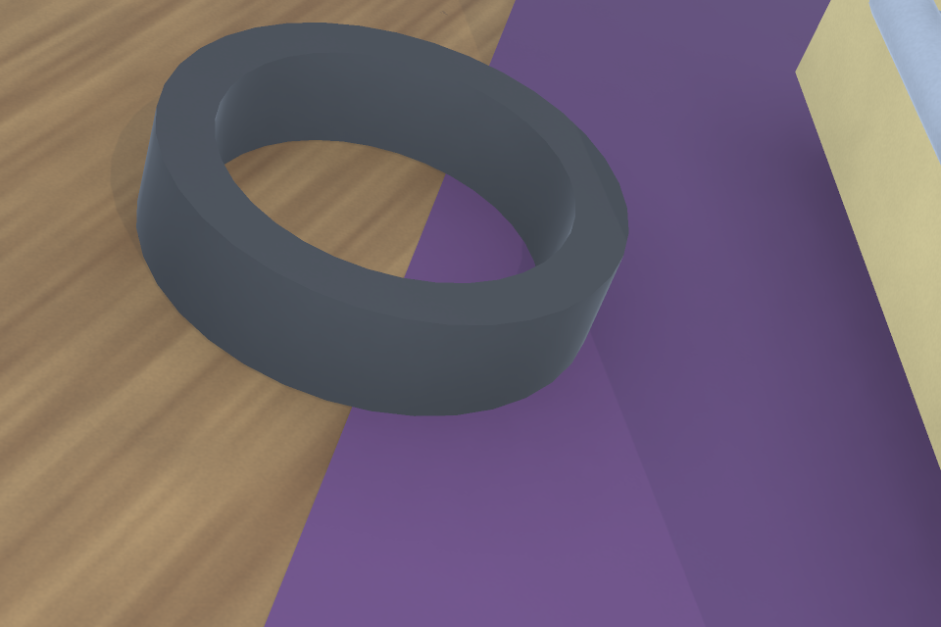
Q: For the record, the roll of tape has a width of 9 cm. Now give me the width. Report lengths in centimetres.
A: 9 cm
